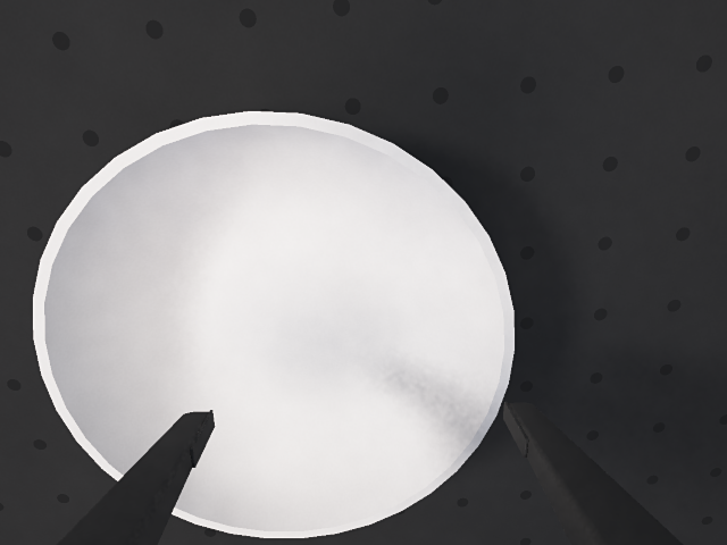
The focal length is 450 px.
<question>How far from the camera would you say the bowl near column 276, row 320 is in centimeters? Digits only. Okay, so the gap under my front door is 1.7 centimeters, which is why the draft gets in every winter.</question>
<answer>16</answer>
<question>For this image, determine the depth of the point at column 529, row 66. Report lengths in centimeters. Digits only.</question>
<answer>14</answer>
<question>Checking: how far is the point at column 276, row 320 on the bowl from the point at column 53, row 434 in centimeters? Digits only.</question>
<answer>10</answer>
